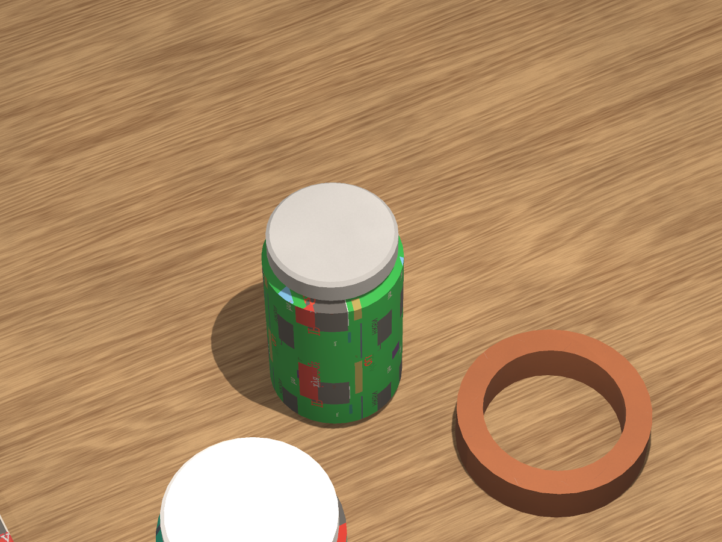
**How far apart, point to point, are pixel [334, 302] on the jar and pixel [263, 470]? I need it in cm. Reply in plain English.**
The vector from pixel [334, 302] on the jar to pixel [263, 470] has a length of 11.6 cm.

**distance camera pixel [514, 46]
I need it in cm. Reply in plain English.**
Measured from the camera, pixel [514, 46] is 128.1 cm away.

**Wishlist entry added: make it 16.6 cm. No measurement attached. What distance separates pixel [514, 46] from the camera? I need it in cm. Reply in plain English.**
The distance from the camera to pixel [514, 46] is 128.1 cm.

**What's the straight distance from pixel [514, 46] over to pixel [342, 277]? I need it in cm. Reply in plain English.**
Taking depth into account, pixel [514, 46] and pixel [342, 277] are 32 cm apart.

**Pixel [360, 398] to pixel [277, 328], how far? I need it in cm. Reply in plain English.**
Straight-line distance, pixel [360, 398] to pixel [277, 328]: 6.5 cm.

